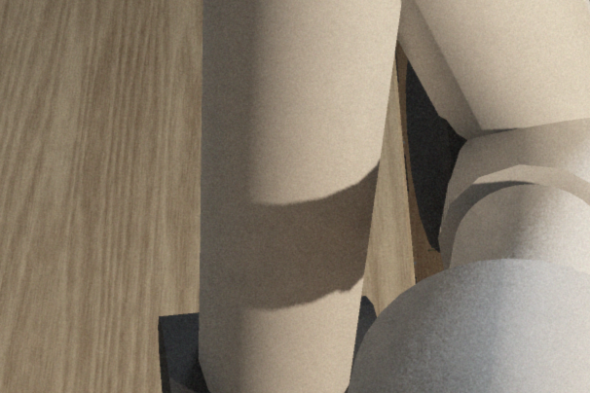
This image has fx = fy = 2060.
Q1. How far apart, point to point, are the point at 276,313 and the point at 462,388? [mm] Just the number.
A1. 181

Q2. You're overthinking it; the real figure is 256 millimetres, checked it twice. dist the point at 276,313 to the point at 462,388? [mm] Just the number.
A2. 256

